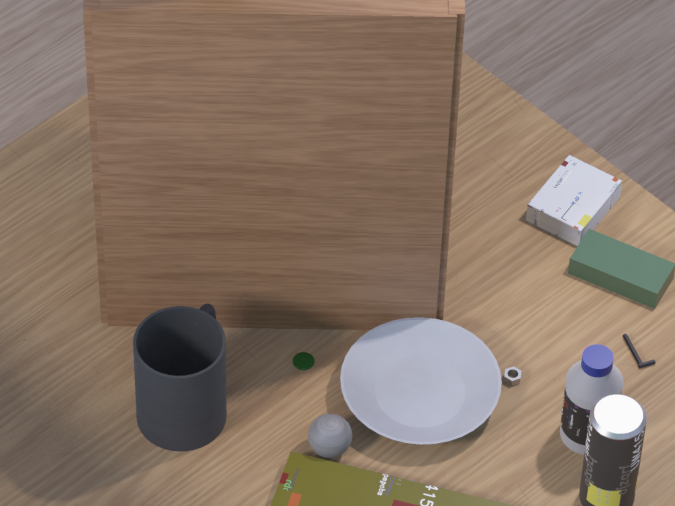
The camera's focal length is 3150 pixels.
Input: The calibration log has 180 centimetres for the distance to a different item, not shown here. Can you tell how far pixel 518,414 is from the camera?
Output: 309 centimetres
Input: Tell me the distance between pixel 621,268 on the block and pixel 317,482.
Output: 41 centimetres
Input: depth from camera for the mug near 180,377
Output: 296 centimetres
